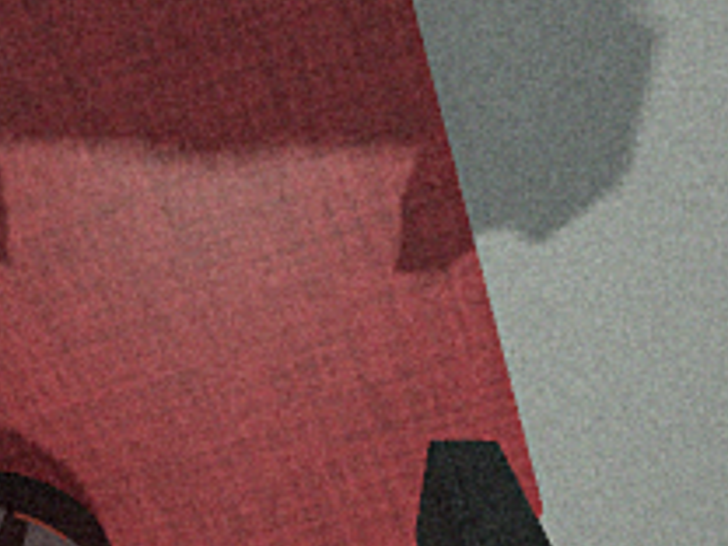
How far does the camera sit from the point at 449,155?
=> Depth: 19.5 cm.
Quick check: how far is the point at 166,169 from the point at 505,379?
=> roughly 10.1 cm
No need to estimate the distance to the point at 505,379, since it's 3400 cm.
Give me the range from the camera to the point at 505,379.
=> About 22.2 cm, going by the photo. Is 3400 cm a typo?
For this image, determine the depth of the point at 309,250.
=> 20 cm or so.
